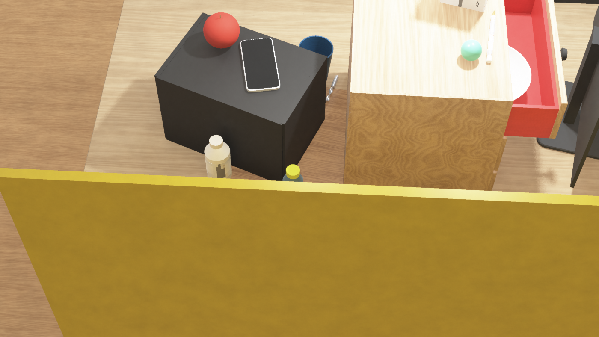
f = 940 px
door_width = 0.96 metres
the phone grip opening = 0.07 metres.
